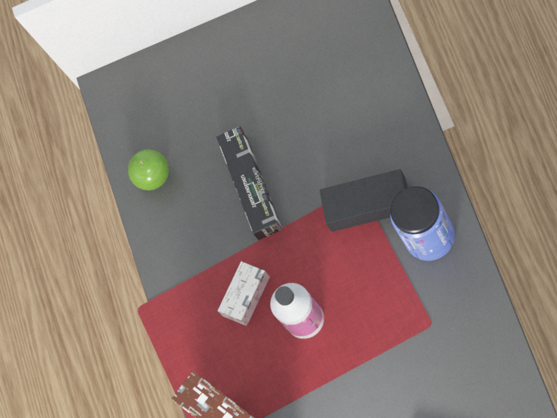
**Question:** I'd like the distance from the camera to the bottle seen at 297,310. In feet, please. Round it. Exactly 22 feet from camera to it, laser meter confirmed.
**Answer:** 22 feet.

